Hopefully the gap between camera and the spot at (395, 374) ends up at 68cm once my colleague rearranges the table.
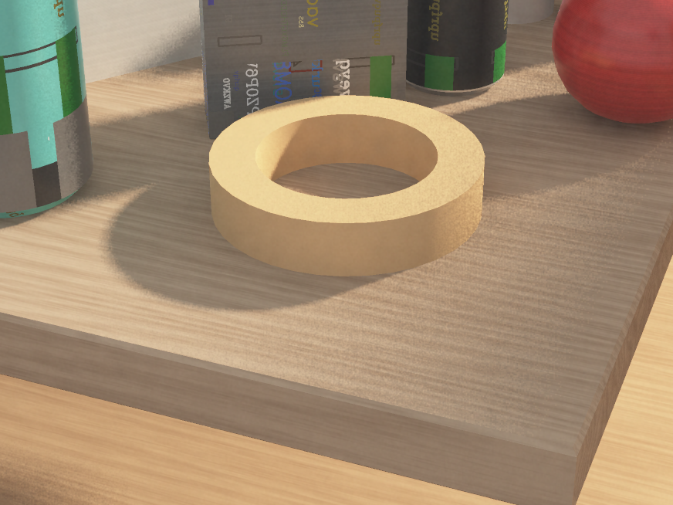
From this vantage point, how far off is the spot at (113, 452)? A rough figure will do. Approximately 154cm
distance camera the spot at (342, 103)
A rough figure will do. Approximately 66cm
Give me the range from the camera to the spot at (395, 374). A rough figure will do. Approximately 52cm
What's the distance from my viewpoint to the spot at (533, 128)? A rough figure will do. Approximately 69cm
